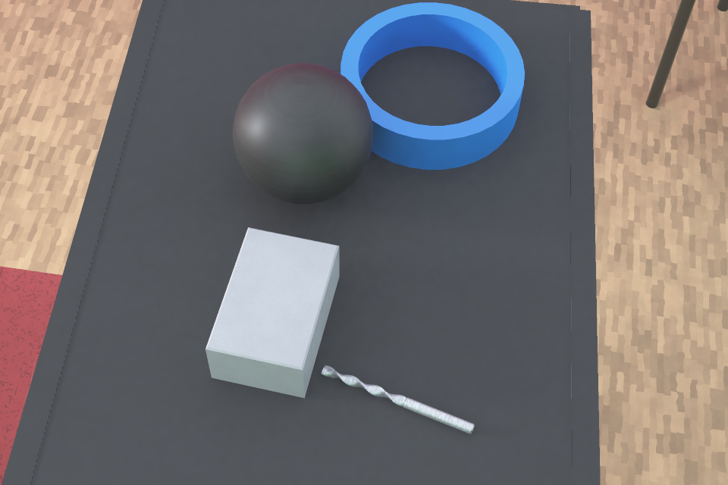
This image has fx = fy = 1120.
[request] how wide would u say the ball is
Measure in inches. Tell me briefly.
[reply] Just about 2.5 in.
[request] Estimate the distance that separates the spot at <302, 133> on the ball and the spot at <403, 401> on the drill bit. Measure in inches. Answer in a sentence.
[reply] It's about 5 in.
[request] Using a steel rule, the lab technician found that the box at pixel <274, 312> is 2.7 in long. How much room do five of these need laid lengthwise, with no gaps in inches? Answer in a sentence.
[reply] It works out to 13.5 in.
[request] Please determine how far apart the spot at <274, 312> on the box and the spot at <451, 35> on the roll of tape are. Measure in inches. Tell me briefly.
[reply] Straight line: 7.9 in.
